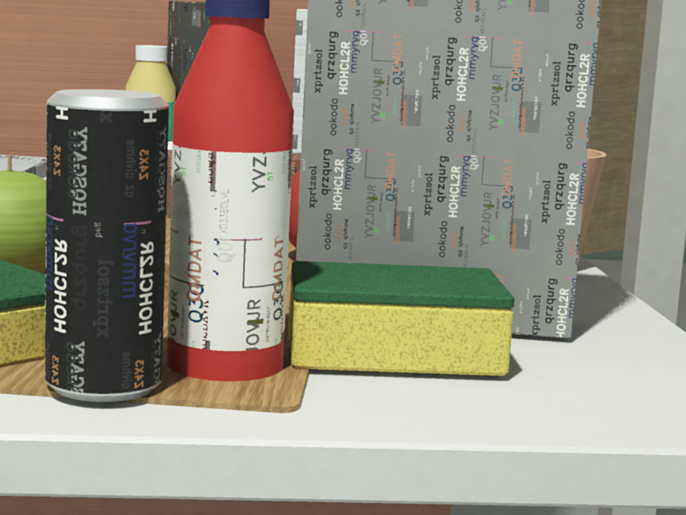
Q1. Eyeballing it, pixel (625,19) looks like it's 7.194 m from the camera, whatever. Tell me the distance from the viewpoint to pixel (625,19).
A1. Approximately 5.648 m.

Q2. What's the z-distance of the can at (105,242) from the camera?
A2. 0.552 m, roughly.

